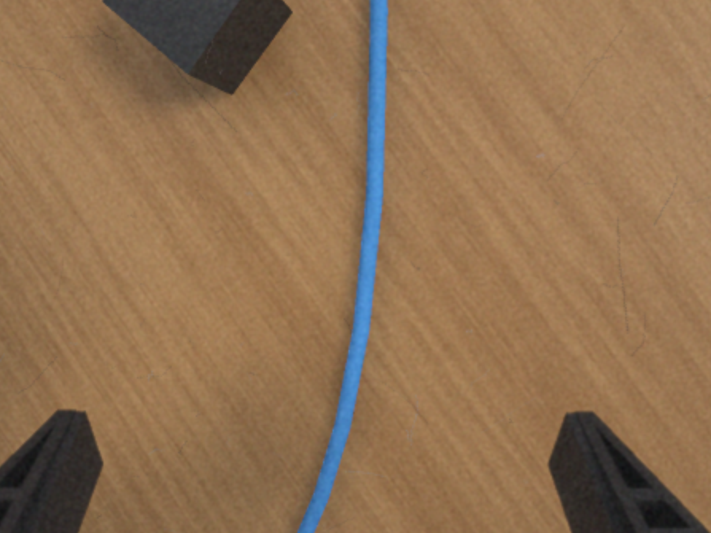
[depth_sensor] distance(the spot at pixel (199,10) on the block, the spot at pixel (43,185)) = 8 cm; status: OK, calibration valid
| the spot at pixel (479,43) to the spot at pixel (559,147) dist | 3 cm |
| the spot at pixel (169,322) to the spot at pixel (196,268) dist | 2 cm |
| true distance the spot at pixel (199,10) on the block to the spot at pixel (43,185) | 8 cm |
